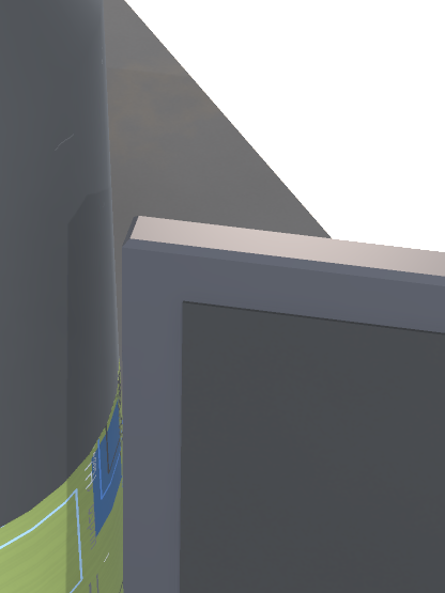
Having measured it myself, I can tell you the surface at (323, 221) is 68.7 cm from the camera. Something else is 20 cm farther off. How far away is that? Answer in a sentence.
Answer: That would be 88.7 cm.
